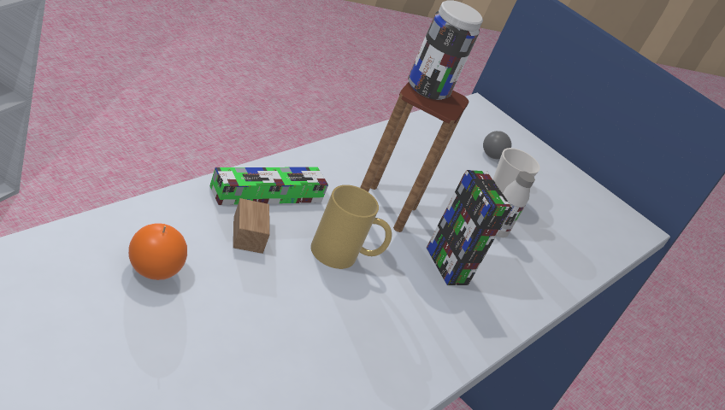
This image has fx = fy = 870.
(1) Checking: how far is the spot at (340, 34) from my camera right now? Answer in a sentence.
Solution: That's 365.9 cm.
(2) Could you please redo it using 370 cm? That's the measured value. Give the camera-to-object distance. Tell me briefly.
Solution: 370 cm.
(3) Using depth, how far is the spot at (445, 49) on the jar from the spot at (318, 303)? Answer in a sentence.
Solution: It comes to 42.5 cm.
